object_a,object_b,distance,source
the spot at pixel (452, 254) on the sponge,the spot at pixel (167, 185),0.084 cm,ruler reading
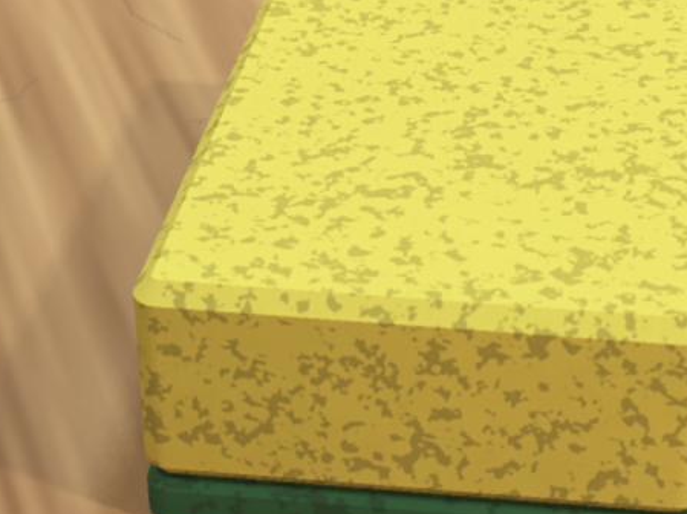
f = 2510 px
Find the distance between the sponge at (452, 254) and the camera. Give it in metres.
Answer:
0.262m
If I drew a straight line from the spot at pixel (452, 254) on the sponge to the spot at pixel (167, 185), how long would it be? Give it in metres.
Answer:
That 0.084 cm doesn't fit this picture. I'd estimate 0.084m.
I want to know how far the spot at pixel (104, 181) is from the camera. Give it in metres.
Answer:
0.339m
